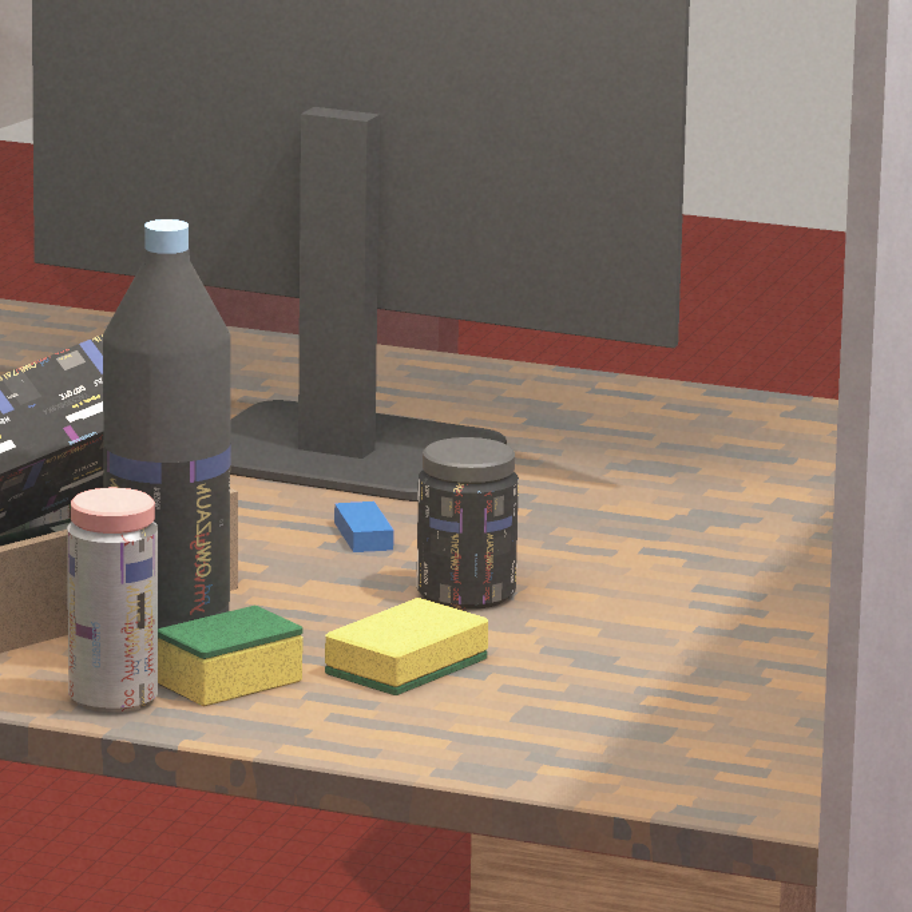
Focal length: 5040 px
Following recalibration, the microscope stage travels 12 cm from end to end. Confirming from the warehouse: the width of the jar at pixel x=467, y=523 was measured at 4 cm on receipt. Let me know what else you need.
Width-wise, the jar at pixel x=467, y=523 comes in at 4 cm.
